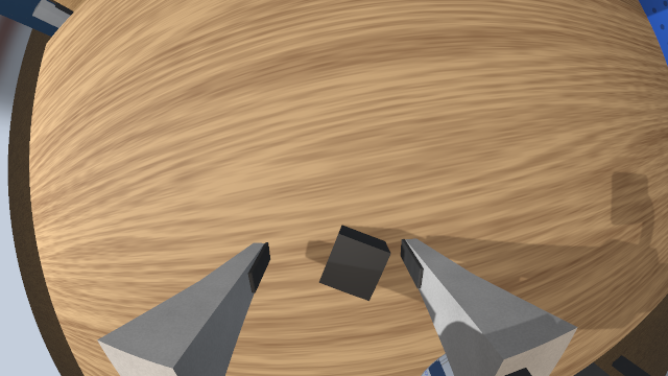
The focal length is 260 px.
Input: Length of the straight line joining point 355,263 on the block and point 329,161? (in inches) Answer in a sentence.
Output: The distance is about 2.4 inches.
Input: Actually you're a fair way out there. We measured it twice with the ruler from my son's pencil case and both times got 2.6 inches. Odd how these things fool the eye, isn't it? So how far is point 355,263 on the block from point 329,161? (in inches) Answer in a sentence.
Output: No need to estimate: it's 2.6 inches.
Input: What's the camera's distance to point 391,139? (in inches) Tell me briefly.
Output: 6.3 inches.
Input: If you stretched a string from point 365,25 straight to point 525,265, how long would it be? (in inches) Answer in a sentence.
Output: I get 8.4 inches.
